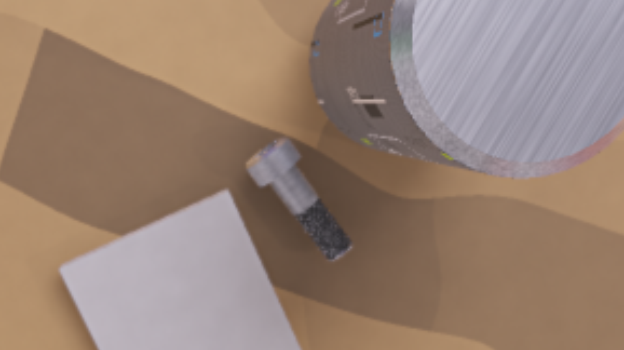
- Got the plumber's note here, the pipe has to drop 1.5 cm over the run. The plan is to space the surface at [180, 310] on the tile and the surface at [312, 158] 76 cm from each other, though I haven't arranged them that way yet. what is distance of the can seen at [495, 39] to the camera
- 20 cm.
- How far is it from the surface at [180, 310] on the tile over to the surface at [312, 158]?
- 7.3 cm.
